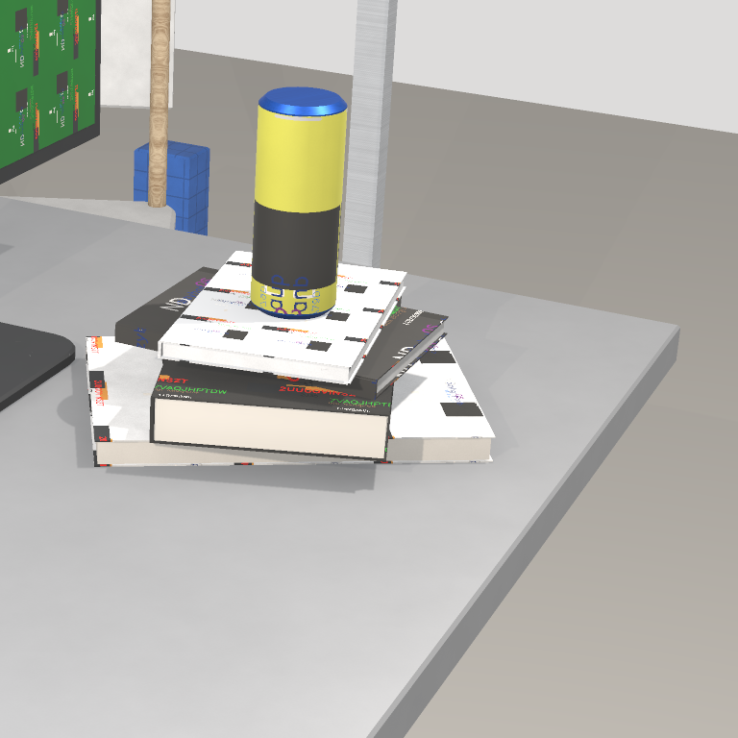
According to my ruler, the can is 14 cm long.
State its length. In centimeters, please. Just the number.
14
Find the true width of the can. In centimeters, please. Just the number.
5.2
